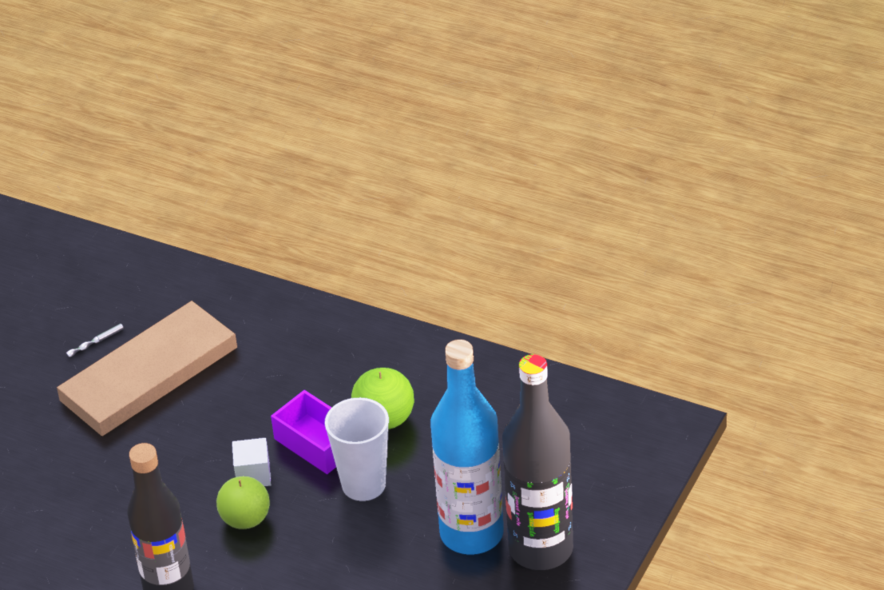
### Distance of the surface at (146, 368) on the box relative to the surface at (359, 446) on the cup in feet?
Just about 1.2 ft.

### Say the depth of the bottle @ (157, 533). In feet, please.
The bottle @ (157, 533) sits about 9.8 ft away.

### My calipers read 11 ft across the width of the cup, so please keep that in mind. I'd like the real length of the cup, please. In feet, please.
Approximately 0.4 ft.

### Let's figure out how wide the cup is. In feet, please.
About 0.2 ft, going by the photo. Is 11 ft a typo?

